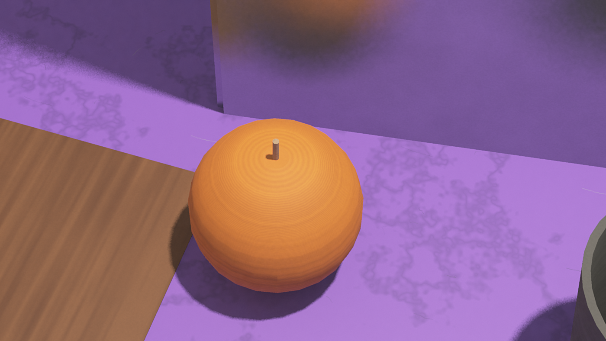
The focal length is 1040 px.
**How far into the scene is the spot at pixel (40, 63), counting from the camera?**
Roughly 50.2 cm.

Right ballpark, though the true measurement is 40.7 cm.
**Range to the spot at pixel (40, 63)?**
40.7 cm from the camera.

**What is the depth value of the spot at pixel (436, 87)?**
The depth is 36.2 cm.

